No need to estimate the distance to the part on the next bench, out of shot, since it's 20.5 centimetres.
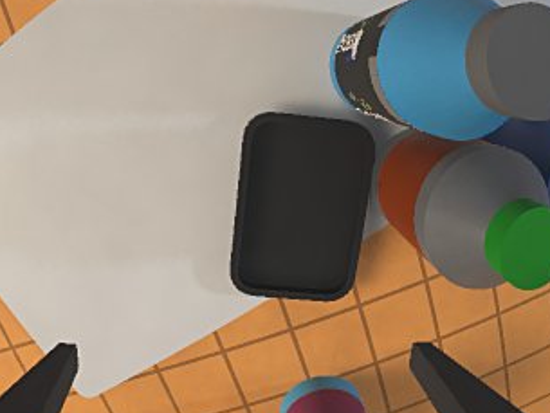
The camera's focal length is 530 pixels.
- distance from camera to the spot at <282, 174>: 28 centimetres
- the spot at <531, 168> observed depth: 19.8 centimetres
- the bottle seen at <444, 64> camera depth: 14.4 centimetres
